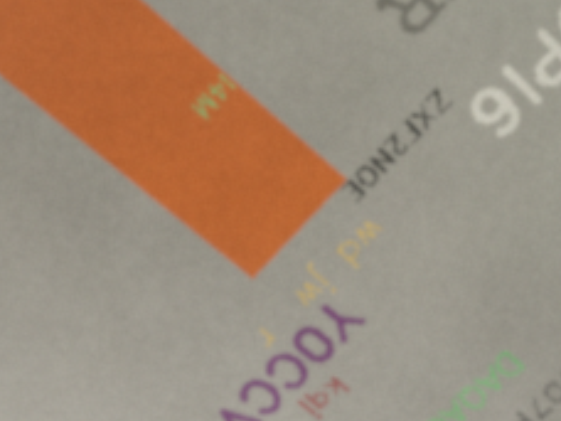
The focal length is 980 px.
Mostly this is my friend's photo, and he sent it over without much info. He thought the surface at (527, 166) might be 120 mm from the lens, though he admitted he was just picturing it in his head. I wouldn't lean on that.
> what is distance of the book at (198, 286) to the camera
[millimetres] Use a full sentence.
The distance from the camera to the book at (198, 286) is 88 mm.
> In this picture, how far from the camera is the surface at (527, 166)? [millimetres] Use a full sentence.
The surface at (527, 166) has a depth from the camera of 88 mm.
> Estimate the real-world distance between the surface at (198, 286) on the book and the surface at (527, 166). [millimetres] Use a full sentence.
The segment joining the surface at (198, 286) on the book and the surface at (527, 166) has a length of 31 mm.
